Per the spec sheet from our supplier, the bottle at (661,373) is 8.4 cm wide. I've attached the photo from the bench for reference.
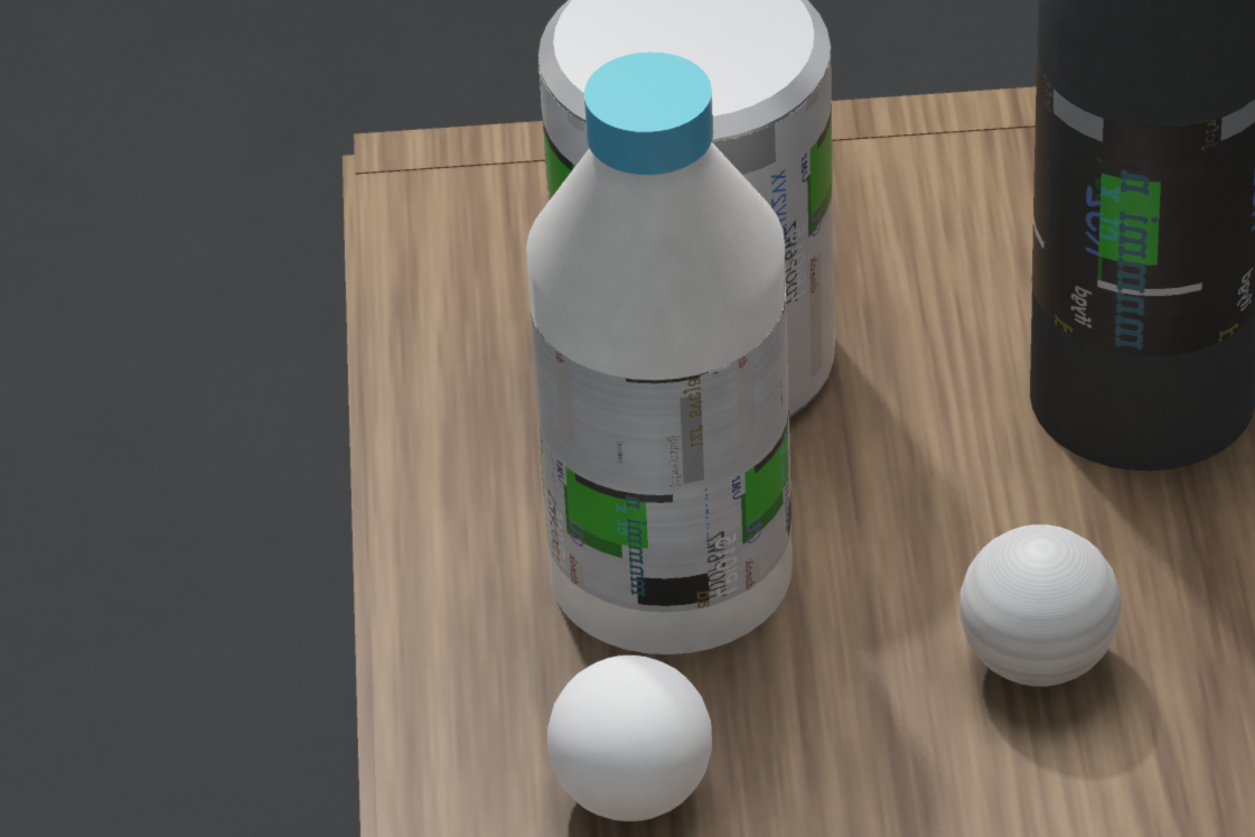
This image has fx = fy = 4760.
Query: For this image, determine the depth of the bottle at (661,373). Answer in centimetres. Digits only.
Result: 156
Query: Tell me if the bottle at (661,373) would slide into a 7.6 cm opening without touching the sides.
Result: no
